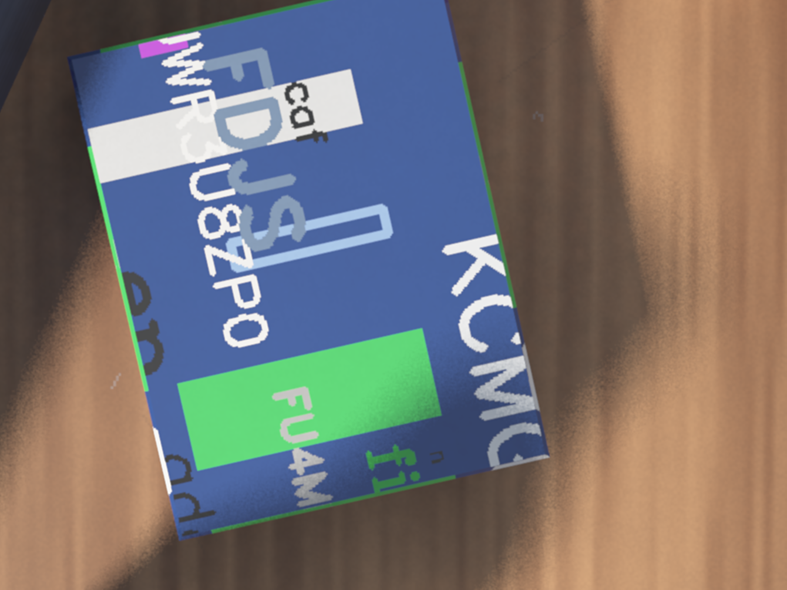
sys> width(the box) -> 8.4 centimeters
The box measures 8.4 centimeters across.
